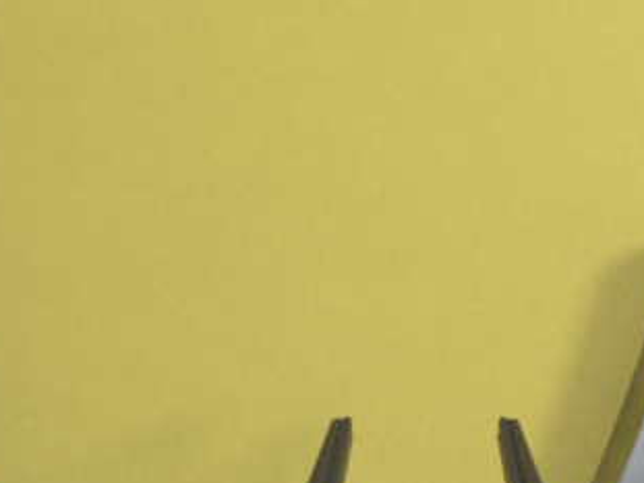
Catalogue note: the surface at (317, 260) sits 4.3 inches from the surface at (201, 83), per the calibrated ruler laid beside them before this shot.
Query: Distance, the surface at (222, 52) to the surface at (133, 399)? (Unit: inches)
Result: approximately 7.6 inches
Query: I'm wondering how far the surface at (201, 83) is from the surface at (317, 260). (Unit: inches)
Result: 4.3 inches
